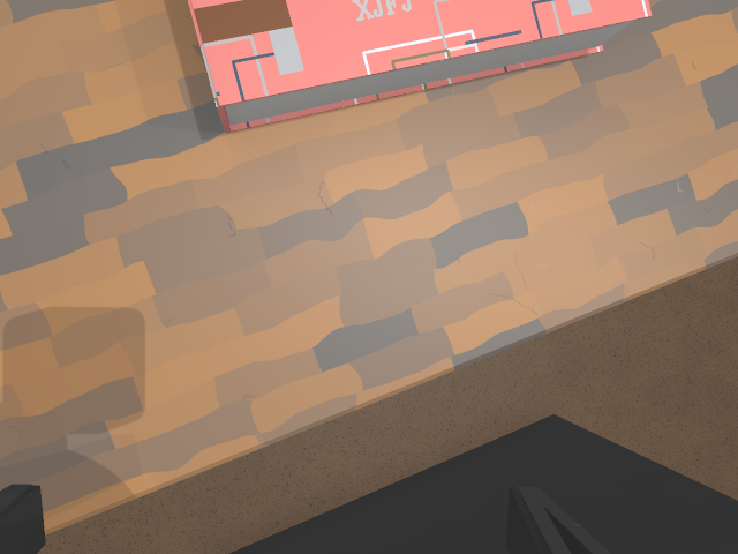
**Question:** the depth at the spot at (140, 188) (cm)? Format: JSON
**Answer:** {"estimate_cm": 18.7}

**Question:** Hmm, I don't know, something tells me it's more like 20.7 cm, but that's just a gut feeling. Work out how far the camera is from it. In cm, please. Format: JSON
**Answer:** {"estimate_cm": 18.7}

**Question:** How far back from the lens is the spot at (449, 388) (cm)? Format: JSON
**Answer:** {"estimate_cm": 89.4}

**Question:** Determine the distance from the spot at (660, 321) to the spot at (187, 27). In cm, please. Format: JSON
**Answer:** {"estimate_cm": 96.4}

